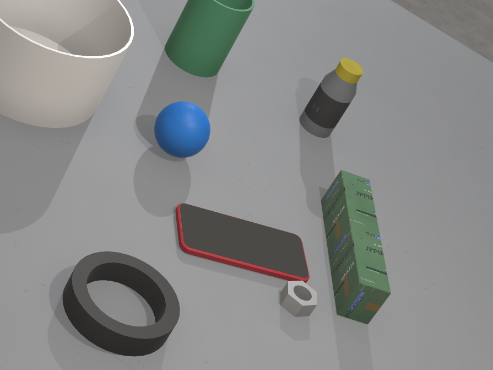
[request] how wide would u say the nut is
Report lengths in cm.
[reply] 3.6 cm
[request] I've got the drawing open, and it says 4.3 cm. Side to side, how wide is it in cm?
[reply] 4.3 cm
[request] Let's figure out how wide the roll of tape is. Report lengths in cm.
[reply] 12 cm
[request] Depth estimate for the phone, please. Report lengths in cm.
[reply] 155.1 cm
